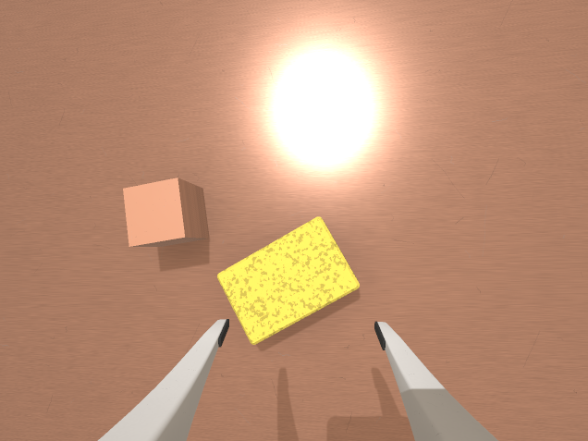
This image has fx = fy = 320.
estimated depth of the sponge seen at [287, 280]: 26.5 centimetres
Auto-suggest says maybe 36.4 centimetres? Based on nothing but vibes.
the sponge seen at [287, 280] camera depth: 26.5 centimetres
